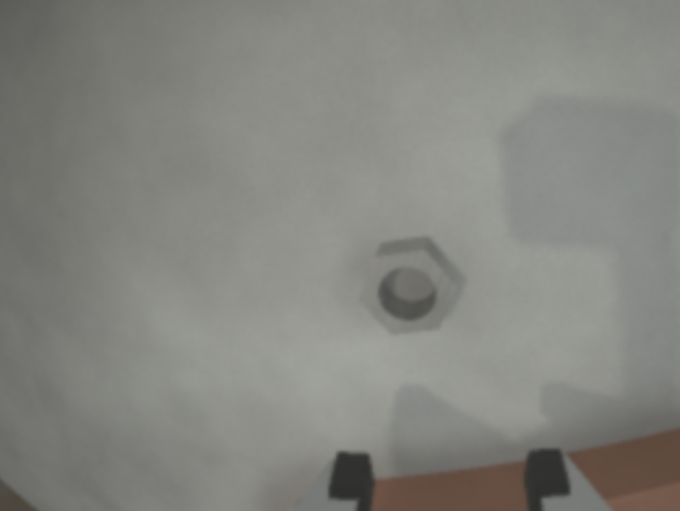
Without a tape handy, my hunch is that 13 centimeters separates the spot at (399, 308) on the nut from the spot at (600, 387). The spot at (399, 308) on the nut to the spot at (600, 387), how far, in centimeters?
6.1 centimeters
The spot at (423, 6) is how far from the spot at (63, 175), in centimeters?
11.1 centimeters
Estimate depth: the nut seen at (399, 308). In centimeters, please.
10.3 centimeters
